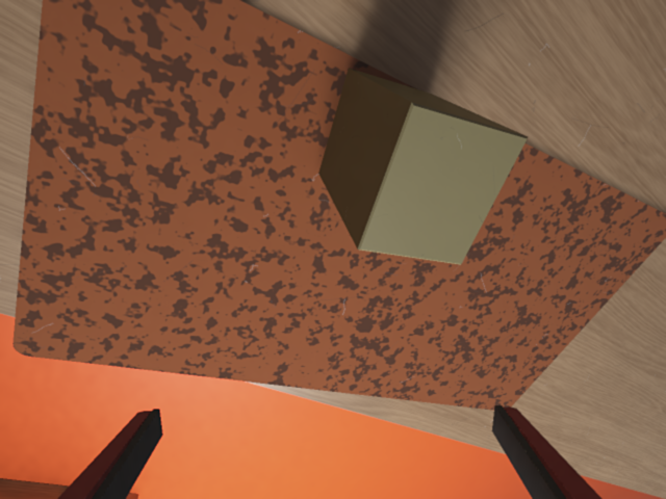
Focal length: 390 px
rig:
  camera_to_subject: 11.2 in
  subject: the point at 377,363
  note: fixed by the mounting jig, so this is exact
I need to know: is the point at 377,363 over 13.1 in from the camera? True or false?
false
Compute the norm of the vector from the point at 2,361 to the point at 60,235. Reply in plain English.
It comes to 34.5 in.
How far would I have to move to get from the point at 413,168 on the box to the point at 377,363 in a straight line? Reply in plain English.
I get 7.7 in.
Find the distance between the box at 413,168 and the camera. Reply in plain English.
The depth is 4.8 in.
